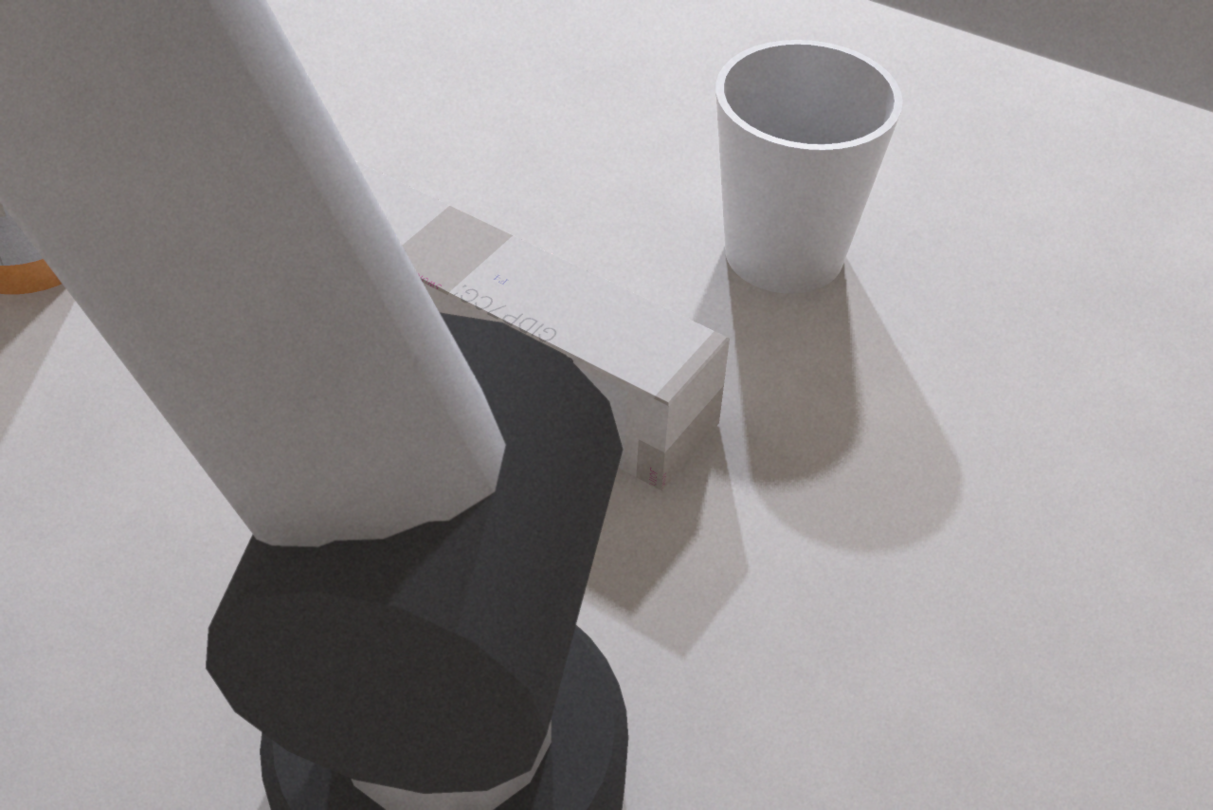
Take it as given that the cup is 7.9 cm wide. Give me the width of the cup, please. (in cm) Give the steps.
Physical span = 7.9 cm (as stated)
Answer: 7.9 cm
